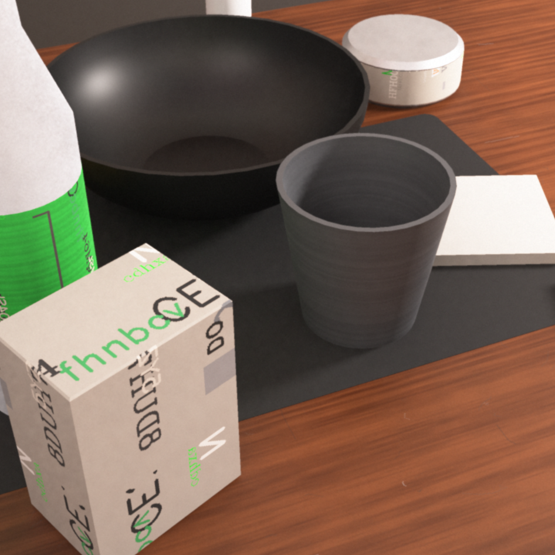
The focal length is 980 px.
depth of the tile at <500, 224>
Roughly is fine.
About 0.56 m.
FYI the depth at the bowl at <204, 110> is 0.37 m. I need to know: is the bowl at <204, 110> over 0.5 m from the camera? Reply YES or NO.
NO.
